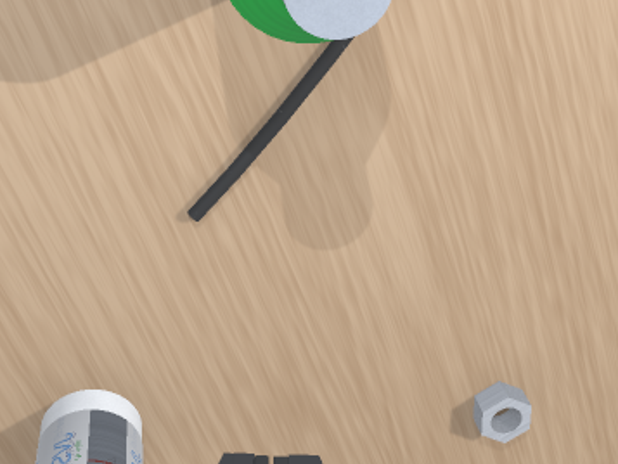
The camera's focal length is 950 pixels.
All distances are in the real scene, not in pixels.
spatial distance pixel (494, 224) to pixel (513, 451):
14.3 cm
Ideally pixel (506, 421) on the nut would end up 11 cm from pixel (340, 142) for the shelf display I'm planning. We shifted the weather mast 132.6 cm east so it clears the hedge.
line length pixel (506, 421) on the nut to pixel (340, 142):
18.6 cm
